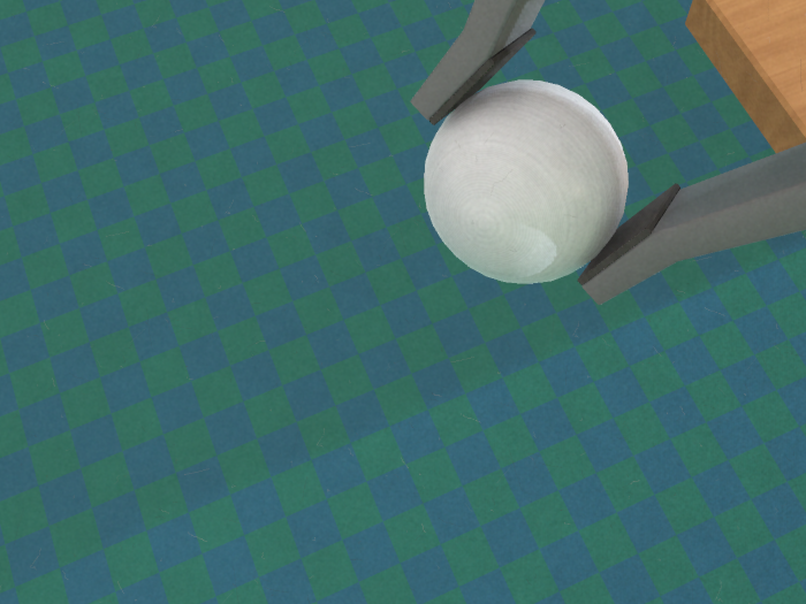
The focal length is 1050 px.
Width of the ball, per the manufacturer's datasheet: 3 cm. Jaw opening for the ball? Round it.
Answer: That's given as 3 cm.
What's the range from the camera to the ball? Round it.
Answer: That's 15 cm.
